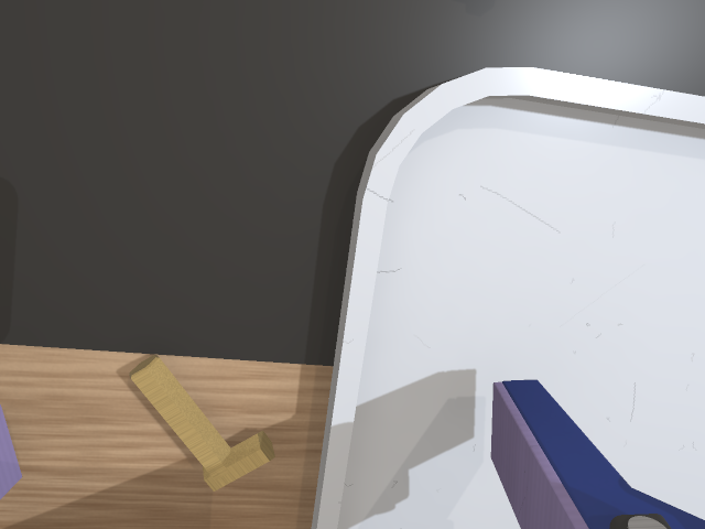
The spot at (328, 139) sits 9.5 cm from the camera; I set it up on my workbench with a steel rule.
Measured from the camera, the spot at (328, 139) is 9.5 cm away.
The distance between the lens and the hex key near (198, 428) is 10.3 cm.
